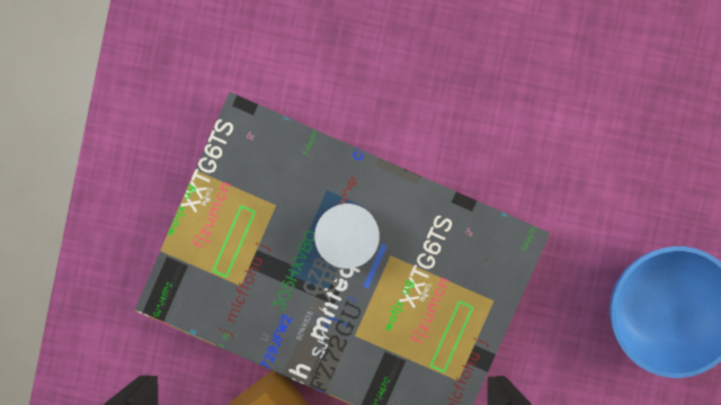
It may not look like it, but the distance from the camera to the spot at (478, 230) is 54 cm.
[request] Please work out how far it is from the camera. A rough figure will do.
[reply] Based on your figure, 54 cm.
